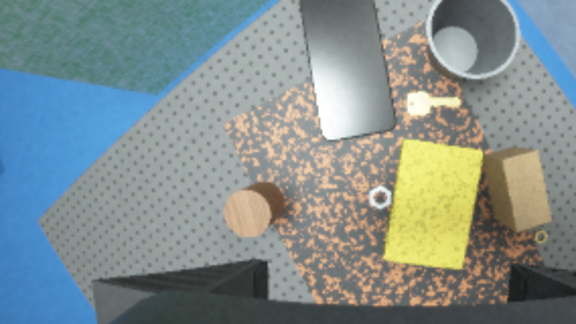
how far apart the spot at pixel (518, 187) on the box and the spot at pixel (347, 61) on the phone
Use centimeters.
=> About 18.9 cm.
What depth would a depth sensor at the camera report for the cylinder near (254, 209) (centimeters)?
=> Roughly 36.3 cm from the viewpoint.
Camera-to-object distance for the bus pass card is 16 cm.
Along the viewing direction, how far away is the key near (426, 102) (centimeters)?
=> Around 38.5 cm.
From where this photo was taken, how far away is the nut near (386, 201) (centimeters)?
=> The depth is 39.2 cm.
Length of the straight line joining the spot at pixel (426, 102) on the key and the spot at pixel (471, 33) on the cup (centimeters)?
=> approx 7.9 cm
